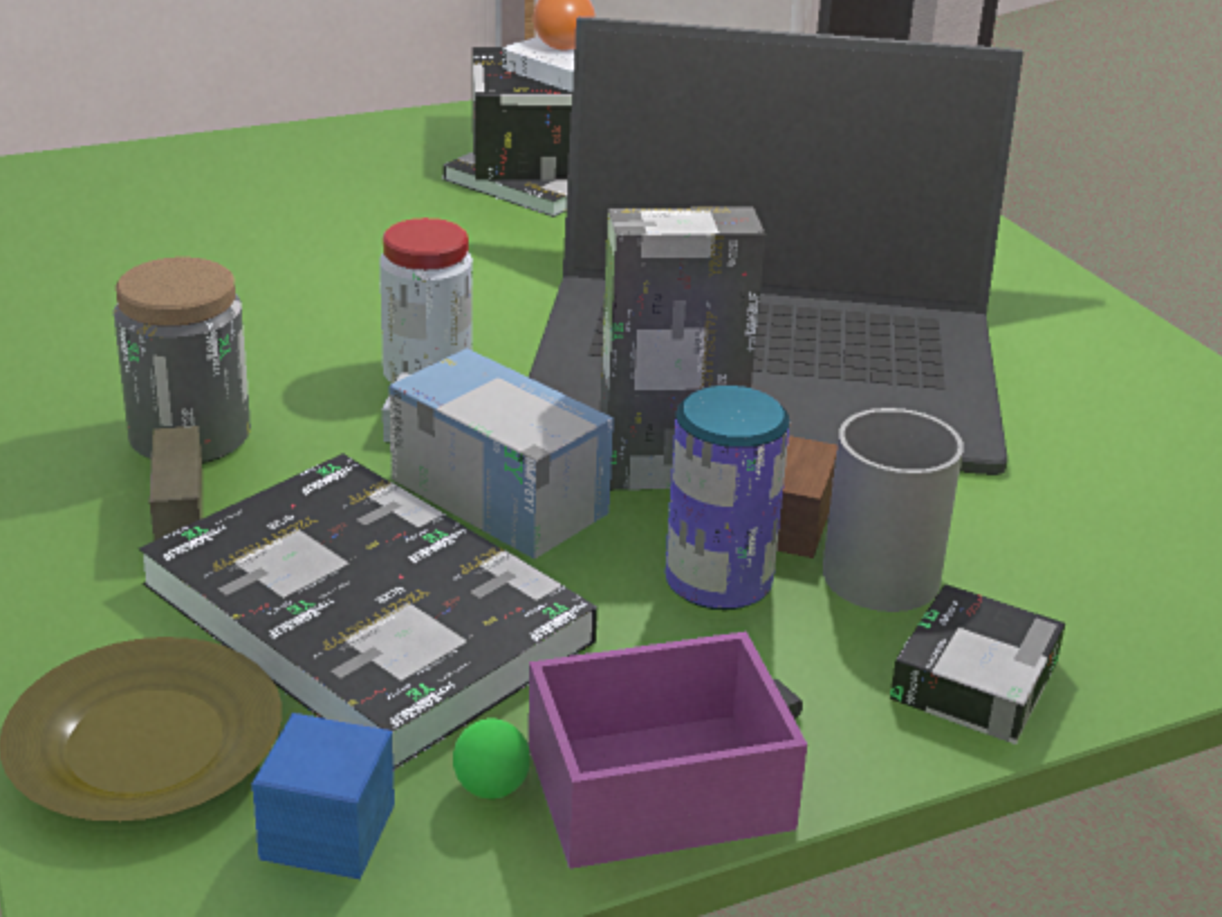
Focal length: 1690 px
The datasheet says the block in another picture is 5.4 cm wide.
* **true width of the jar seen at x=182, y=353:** 7.8 cm
